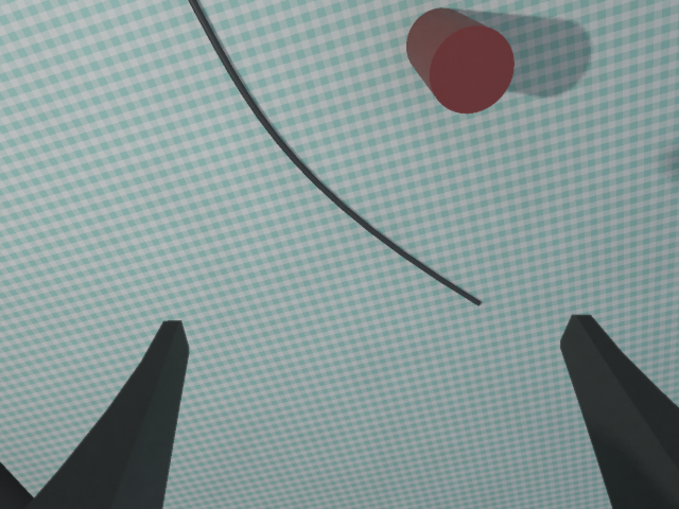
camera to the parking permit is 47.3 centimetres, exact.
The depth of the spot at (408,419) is 50.5 centimetres.
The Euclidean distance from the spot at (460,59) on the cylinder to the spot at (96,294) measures 32.9 centimetres.
